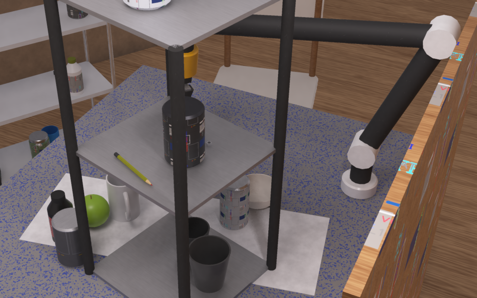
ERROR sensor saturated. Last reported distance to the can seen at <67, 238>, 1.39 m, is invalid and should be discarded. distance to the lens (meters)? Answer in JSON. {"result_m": 1.44}
